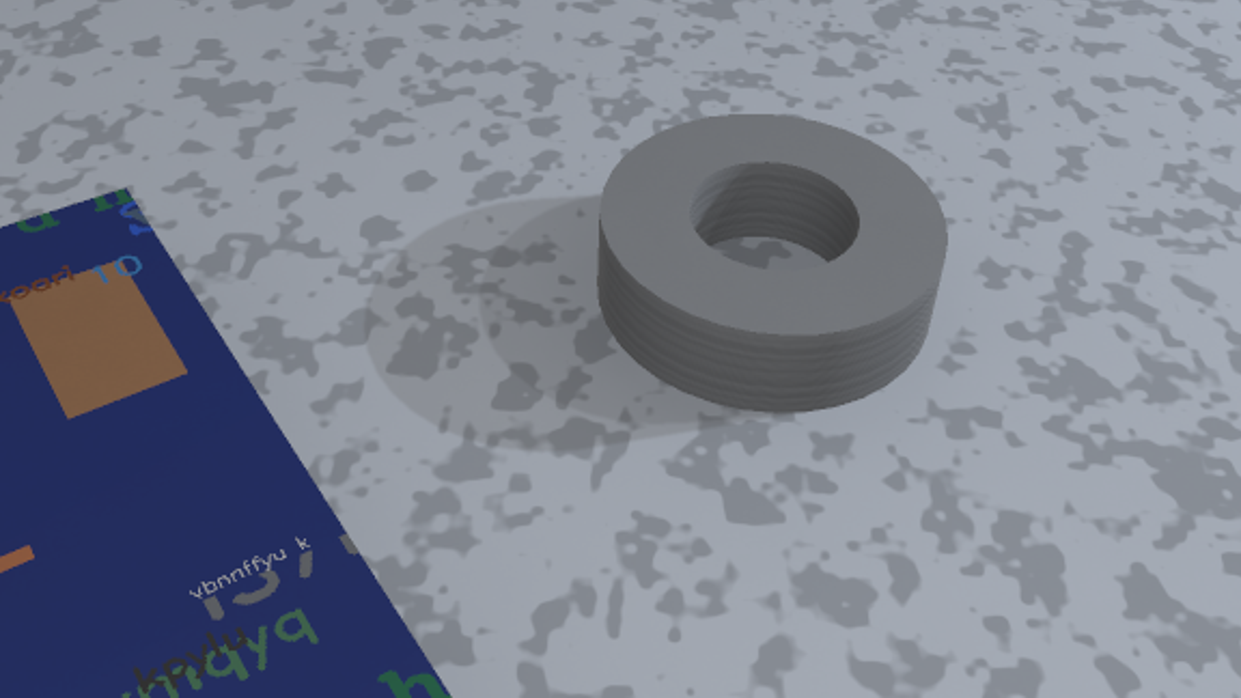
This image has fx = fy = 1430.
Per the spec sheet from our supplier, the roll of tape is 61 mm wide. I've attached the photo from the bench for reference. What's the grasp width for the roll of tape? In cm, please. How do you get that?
Actual span ≈ 6.1 cm (from the question)
There's nothing to calculate: the width is 6.1 cm.
